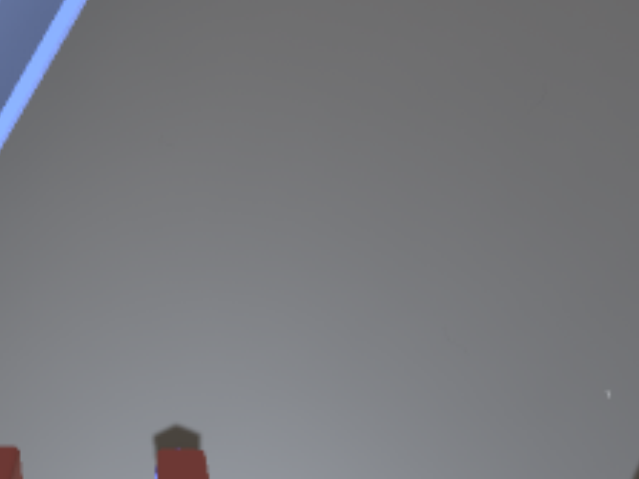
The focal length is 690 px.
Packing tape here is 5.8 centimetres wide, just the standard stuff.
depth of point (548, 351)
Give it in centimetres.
24
